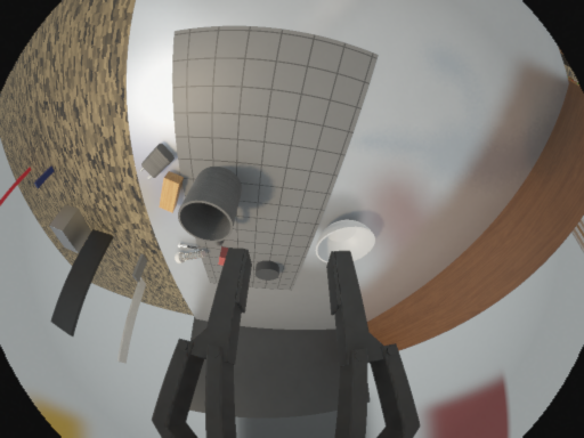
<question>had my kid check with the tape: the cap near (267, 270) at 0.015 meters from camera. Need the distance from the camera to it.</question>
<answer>0.015 meters can't be right. It looks like about 0.416 meters.</answer>
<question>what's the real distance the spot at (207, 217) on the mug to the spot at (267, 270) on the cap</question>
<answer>0.194 meters</answer>
